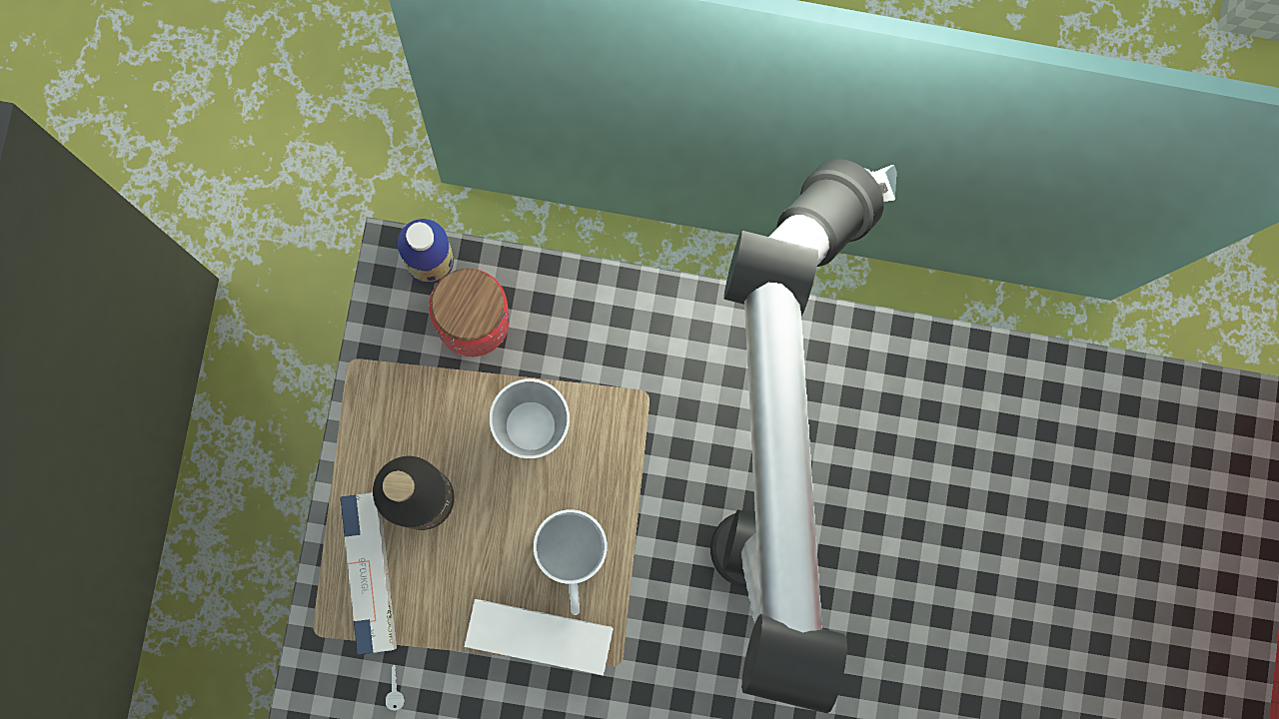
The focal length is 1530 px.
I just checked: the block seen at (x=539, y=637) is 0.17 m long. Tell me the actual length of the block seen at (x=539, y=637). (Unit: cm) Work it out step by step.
Actual size = 17.0 cm, as given
So the length is 17.0 cm.
